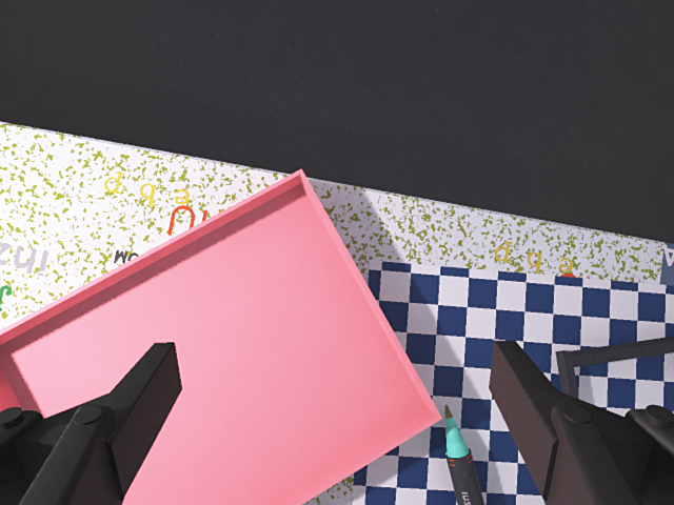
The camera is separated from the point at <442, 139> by 42.2 inches.
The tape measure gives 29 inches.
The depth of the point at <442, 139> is 29 inches.
